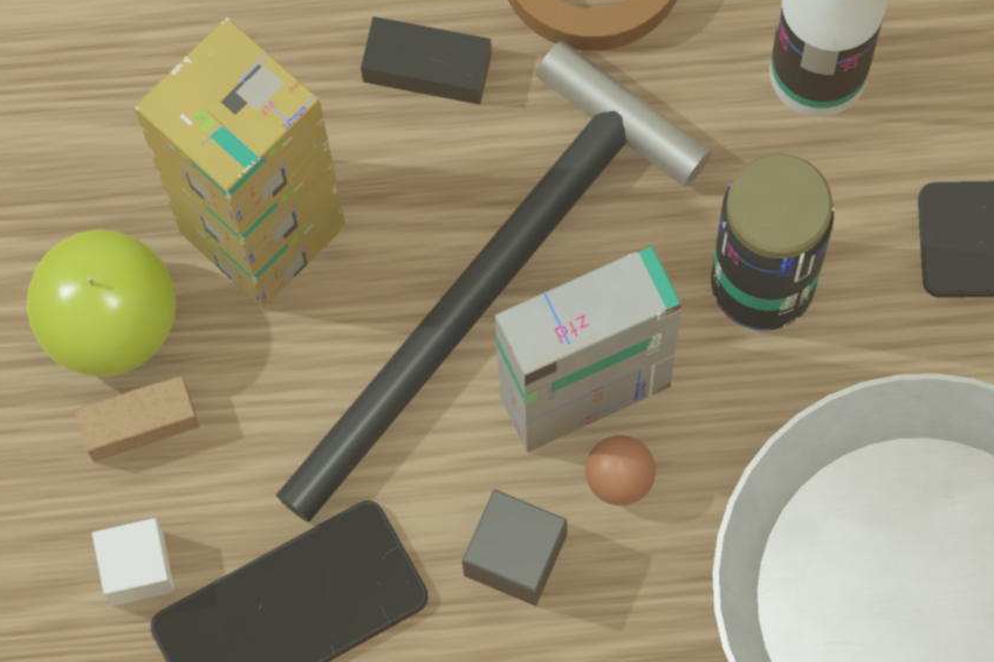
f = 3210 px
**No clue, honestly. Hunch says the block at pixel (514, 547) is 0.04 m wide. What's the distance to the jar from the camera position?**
1.71 m

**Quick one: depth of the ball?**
1.79 m

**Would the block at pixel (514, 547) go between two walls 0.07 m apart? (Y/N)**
Y

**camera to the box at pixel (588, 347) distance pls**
1.67 m

